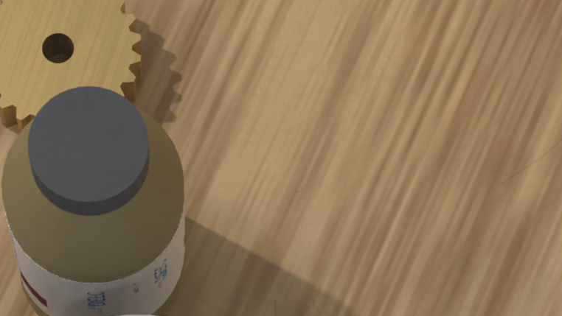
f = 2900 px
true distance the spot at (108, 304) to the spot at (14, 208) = 2 inches
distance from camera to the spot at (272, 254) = 33 inches
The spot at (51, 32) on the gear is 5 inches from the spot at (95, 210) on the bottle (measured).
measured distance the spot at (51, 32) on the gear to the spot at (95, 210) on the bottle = 5 inches
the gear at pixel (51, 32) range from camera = 34 inches
